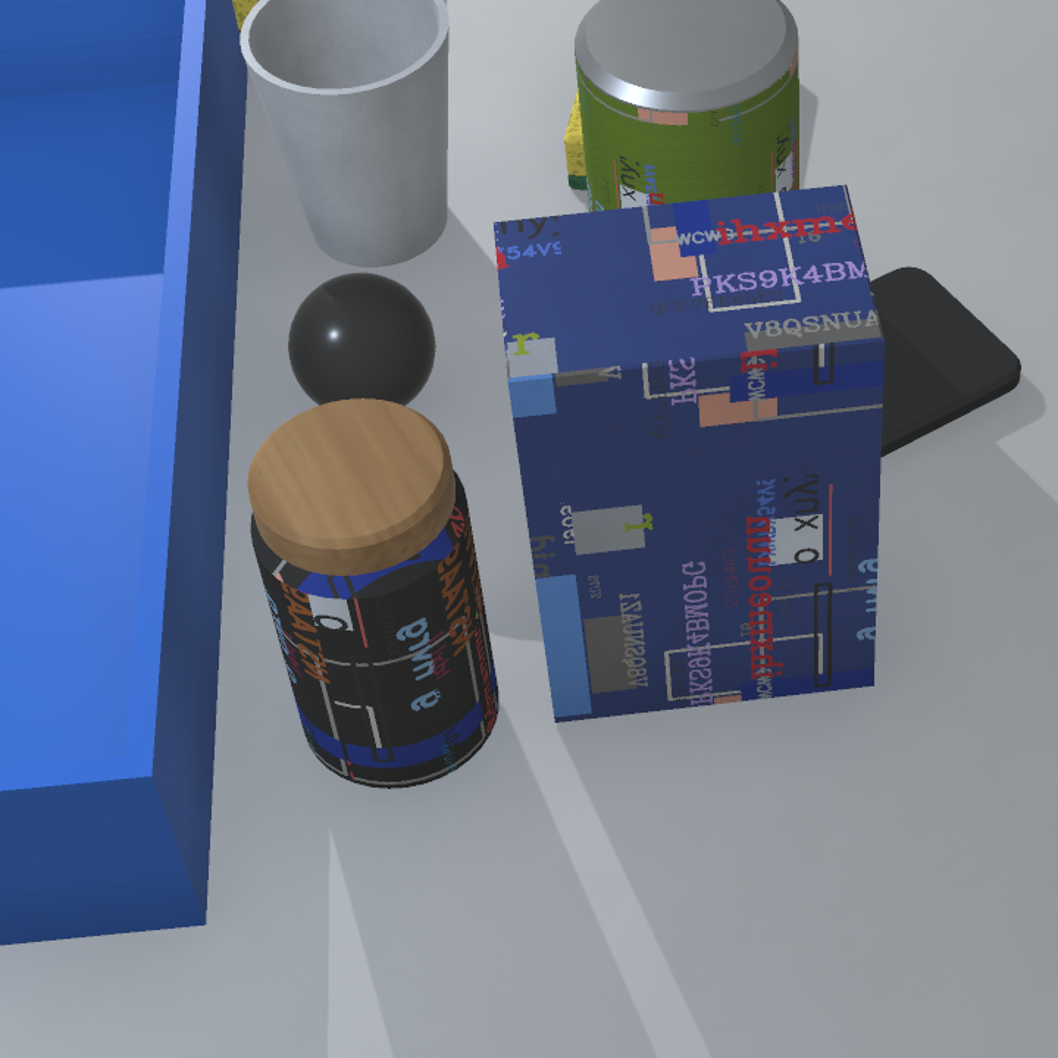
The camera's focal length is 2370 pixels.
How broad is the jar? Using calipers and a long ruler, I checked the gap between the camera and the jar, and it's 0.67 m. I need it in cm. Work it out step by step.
Distance = 67.0 cm, as given
Endpoints: (272, 614), (478, 573)
Size in the image = sqrt((478 - 272)^2 + (614 - 573)^2) = 210 px
Actual size = distance * size in the image / focal length = 67.0 * 210 / 2370 = 5.9 cm
